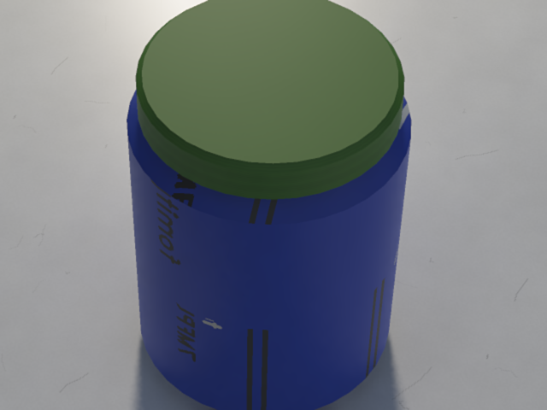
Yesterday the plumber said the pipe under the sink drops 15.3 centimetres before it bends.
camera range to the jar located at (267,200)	46.6 centimetres
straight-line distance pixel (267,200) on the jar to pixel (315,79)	4.2 centimetres
